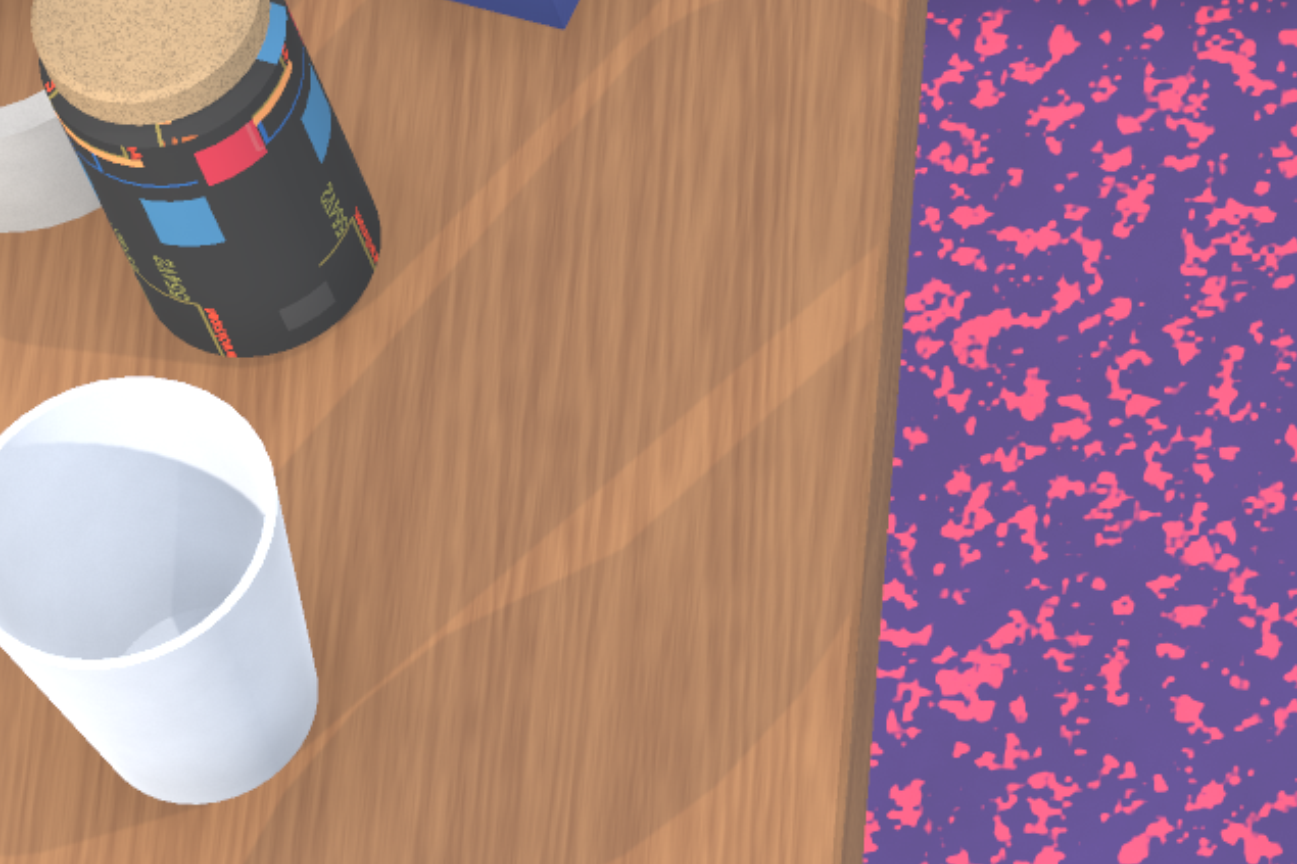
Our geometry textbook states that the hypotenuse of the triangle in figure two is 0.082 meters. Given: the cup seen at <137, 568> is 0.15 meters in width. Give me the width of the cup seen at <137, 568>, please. 0.15 meters
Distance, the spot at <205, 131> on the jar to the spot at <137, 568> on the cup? about 0.16 meters
